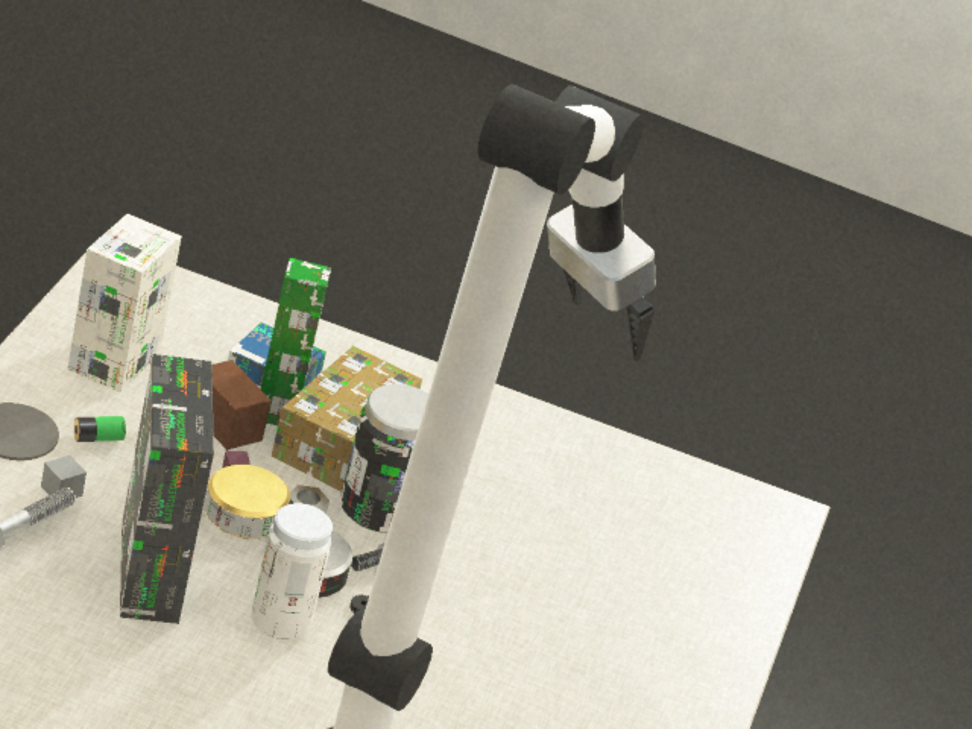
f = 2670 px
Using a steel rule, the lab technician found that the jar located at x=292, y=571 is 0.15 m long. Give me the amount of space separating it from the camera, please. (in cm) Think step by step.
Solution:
True size = 15.0 cm (as stated)
Edge pixels: (277, 636), (307, 505)
Apparent size = √((307 − 277)² + (636 − 505)²) = 134 px
Depth = focal length × true size / apparent size = 2670 × 15.0 / 134 = 298.9 cm
